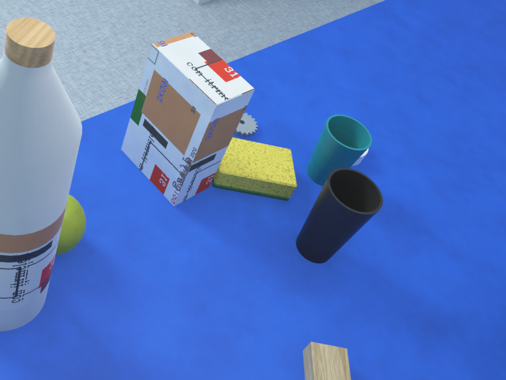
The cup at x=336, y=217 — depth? 69 centimetres.
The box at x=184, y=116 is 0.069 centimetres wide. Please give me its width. It looks closer to 12 centimetres, so I'd double-check that 0.069 centimetres.
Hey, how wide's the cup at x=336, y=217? 6 centimetres.
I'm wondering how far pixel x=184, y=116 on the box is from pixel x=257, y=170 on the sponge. 16 centimetres.
